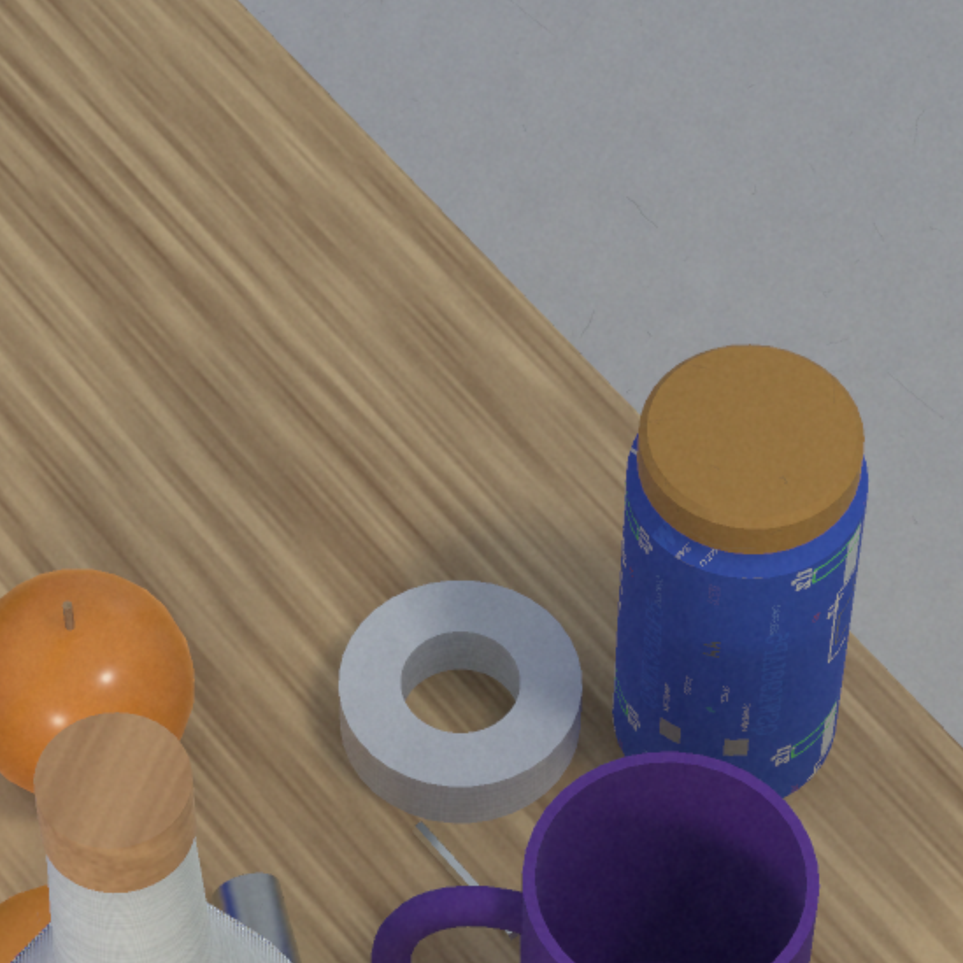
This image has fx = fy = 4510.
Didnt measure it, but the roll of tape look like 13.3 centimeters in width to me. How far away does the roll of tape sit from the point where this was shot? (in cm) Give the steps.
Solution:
Real span ≈ 6.4 cm
Endpoints: (339, 701), (581, 701)
Span in the image = 581 - 339 = 242 px
Depth = focal length · real span / span in the image = 4510 · 6.4 / 242 = 119.3 cm
